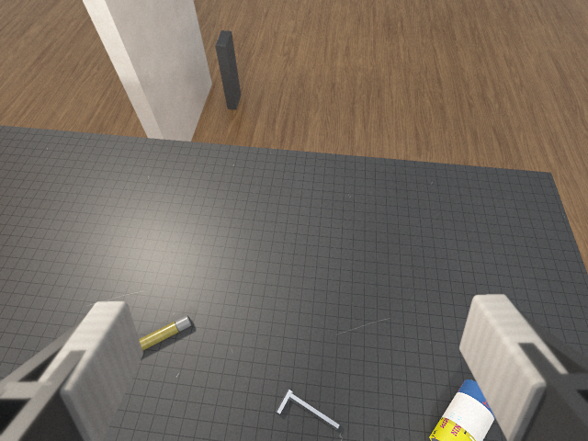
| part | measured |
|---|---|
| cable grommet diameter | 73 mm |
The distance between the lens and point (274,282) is 390 mm.
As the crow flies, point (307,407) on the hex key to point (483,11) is 2623 mm.
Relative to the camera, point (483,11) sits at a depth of 2168 mm.
